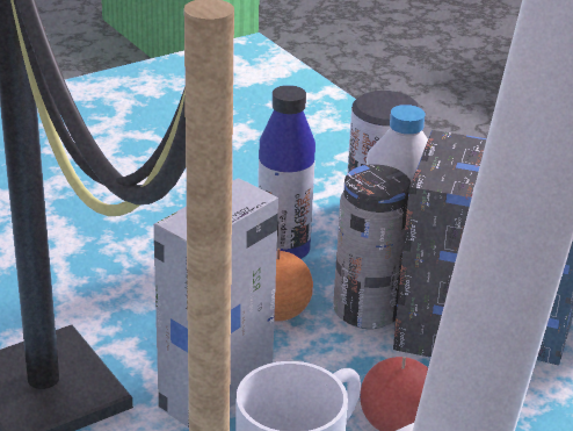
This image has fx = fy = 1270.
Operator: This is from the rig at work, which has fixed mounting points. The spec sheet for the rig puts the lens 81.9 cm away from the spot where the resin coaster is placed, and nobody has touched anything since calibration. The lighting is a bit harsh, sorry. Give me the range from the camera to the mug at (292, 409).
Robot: 95.5 cm
